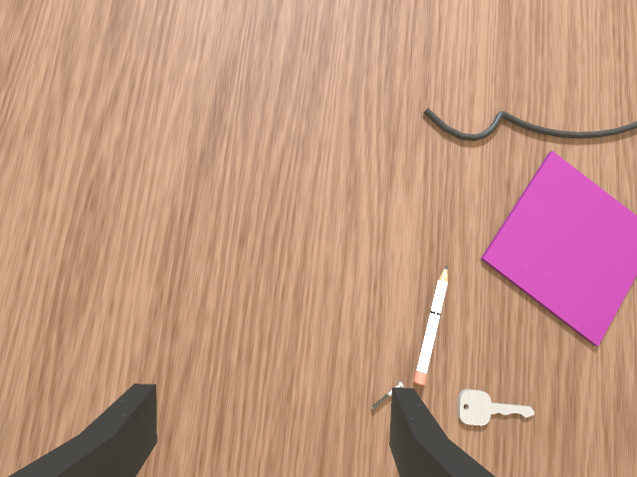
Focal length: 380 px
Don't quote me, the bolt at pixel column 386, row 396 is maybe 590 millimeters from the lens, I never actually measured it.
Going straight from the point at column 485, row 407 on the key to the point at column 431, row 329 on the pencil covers 67 millimeters.
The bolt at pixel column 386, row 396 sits 262 millimeters from the camera.
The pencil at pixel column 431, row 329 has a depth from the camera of 268 millimeters.
